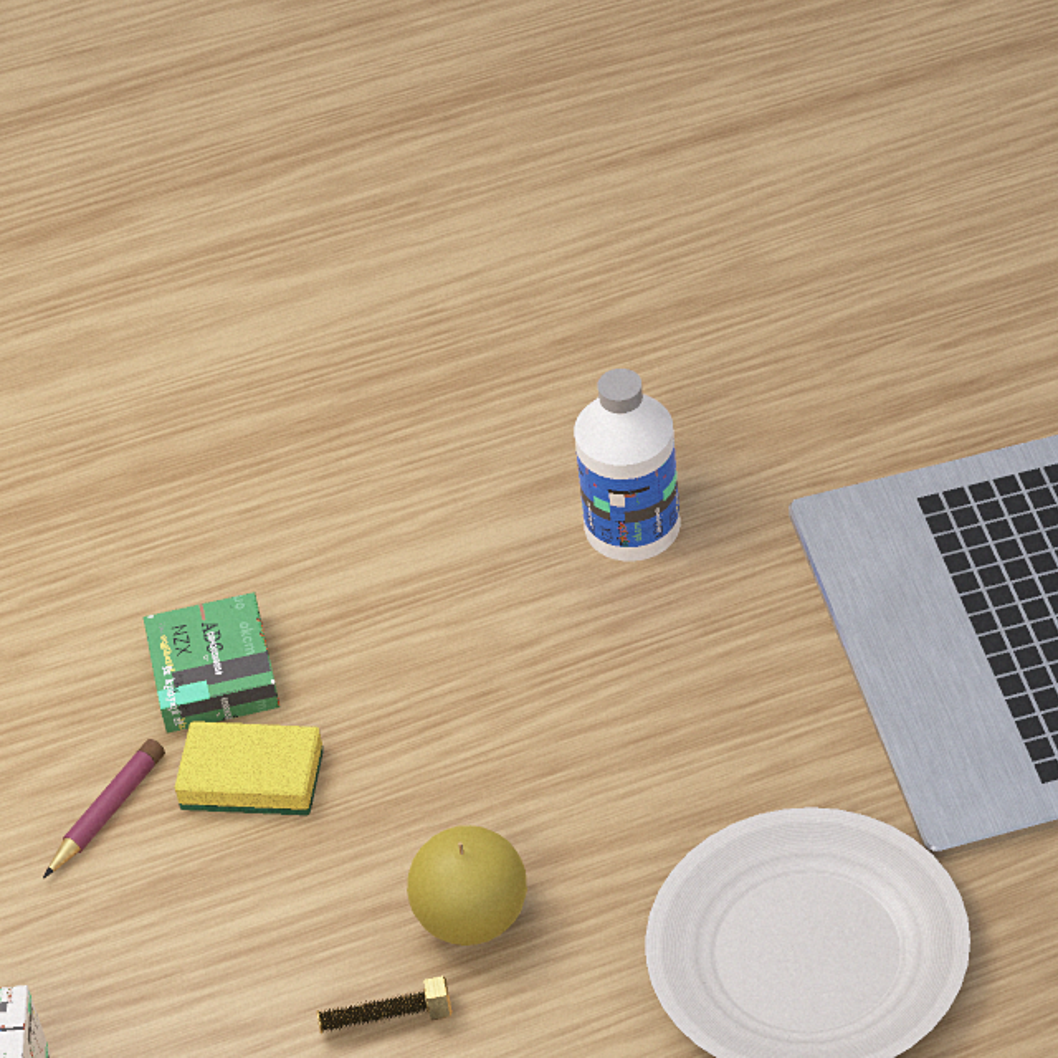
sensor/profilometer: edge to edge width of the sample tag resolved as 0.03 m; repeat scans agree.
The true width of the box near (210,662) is 0.08 m.
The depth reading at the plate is 2.2 m.
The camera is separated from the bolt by 2.15 m.
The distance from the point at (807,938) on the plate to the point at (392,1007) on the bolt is 0.27 m.
